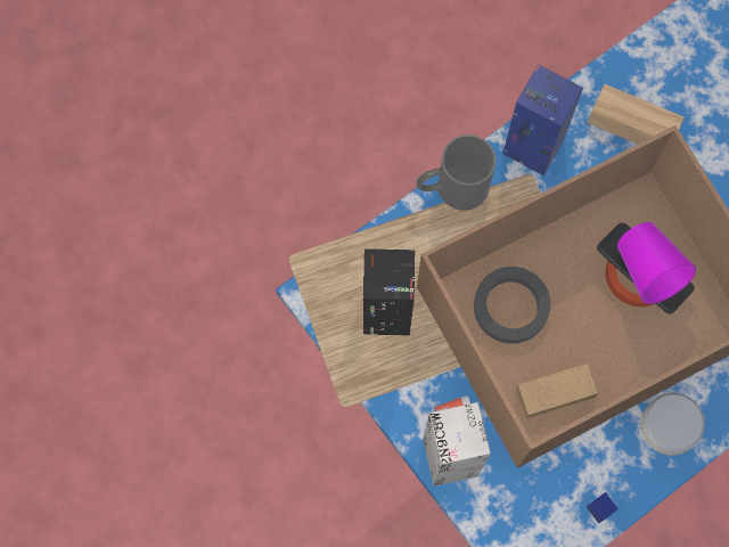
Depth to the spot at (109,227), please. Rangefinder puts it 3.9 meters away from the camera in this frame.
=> 3.9 meters.
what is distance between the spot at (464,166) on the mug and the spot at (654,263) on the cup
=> 0.44 meters.
